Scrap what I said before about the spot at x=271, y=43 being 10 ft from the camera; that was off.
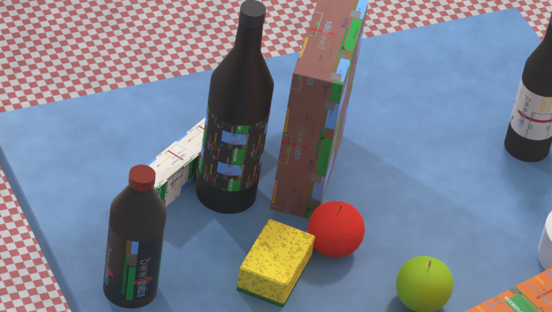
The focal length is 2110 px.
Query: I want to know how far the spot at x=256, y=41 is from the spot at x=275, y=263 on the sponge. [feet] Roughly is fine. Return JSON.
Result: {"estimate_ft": 1}
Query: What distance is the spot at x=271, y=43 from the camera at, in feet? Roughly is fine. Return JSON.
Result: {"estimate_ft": 13}
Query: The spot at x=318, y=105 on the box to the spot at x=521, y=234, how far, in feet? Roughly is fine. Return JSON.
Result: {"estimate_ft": 1}
